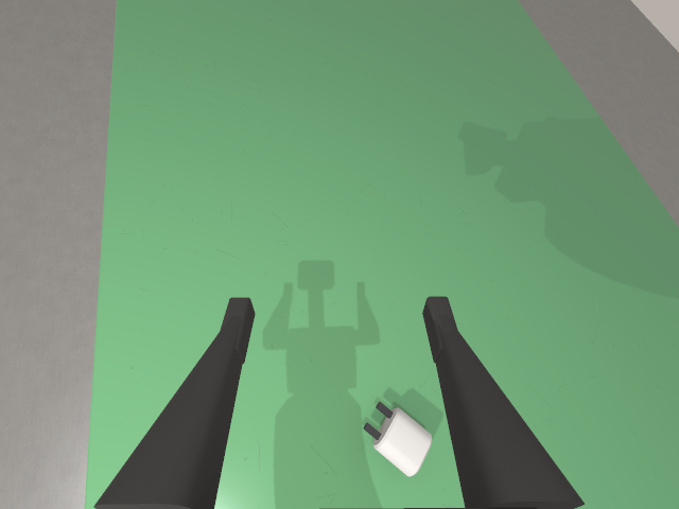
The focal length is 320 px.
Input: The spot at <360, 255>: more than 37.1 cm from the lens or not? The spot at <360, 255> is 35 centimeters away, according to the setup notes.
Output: No
